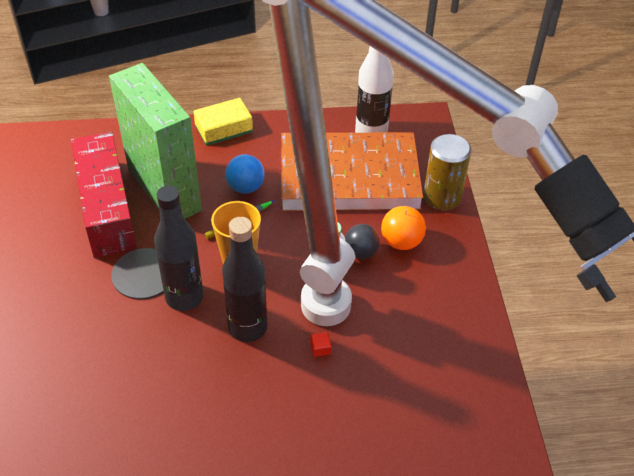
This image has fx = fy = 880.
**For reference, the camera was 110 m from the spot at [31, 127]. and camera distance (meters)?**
Roughly 1.62 m. The 110 m figure must have the wrong number or unit.

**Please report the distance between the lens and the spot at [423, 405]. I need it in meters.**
1.26 m

